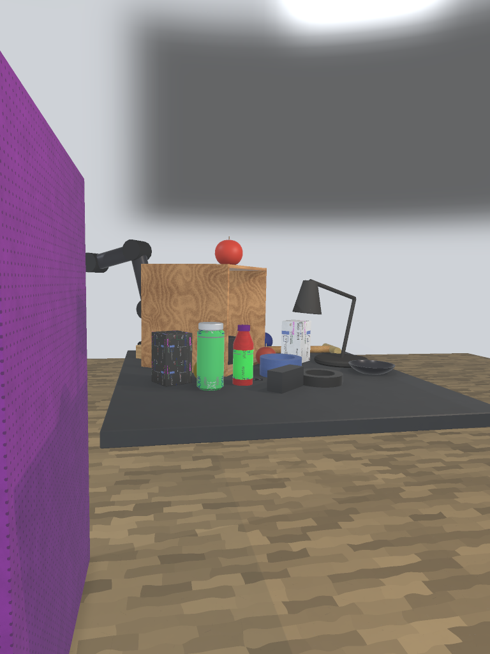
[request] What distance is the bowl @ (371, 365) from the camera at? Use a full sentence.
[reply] The distance from the camera to the bowl @ (371, 365) is 127.7 centimeters.
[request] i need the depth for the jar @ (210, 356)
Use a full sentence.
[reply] The distance between the lens and the jar @ (210, 356) is 97.2 centimeters.
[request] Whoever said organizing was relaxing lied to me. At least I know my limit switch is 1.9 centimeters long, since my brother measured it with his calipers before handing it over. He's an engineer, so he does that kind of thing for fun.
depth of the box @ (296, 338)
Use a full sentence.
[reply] The camera is separated from the box @ (296, 338) by 134.2 centimeters.
